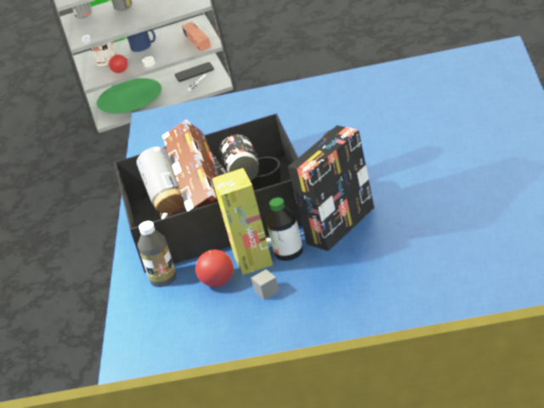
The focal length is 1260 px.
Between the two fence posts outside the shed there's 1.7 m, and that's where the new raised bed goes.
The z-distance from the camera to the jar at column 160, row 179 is 2.79 m.
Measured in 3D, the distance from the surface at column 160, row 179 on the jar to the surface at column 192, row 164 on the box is 0.08 m.
